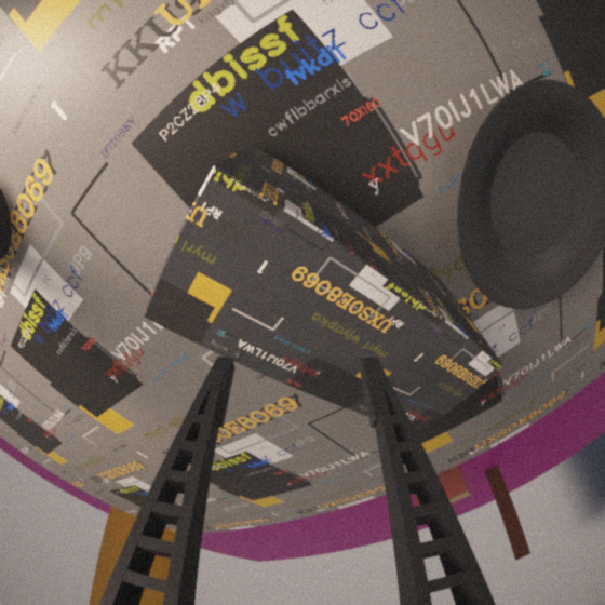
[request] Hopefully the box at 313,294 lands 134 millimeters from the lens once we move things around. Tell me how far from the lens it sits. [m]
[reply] Approx. 0.108 meters
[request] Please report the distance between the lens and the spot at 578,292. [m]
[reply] Approx. 0.228 meters
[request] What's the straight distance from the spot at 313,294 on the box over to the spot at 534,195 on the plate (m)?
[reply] Approx. 0.196 meters
